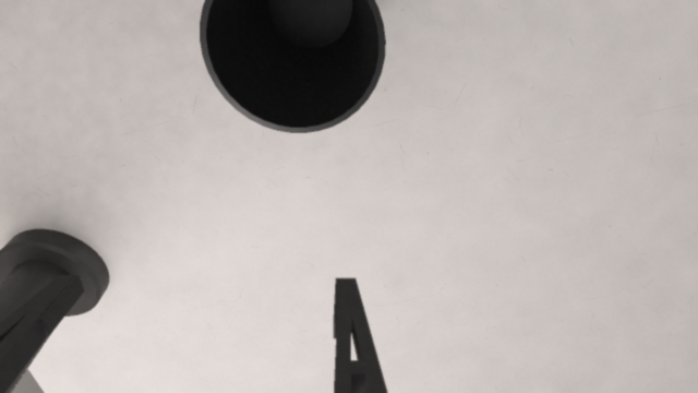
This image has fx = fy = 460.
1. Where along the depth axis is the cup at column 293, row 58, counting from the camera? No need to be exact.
11 inches
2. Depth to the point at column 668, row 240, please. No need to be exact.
15 inches
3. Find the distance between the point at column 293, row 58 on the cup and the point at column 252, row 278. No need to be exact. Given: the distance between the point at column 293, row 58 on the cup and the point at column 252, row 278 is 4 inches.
4 inches
